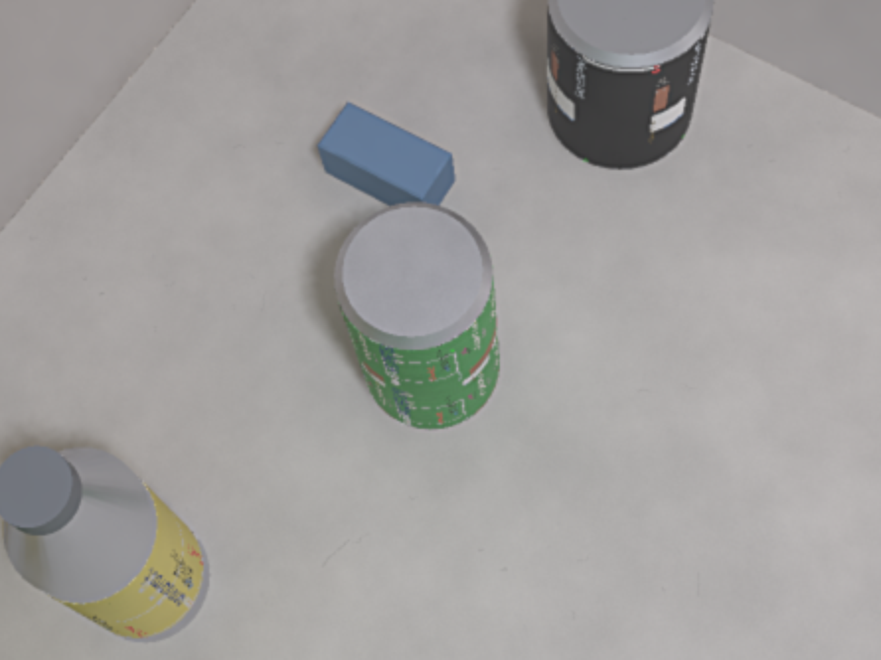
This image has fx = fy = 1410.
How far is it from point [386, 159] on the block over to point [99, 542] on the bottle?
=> approx. 0.256 m
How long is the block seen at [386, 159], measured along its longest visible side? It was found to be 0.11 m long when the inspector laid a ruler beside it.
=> 0.11 m
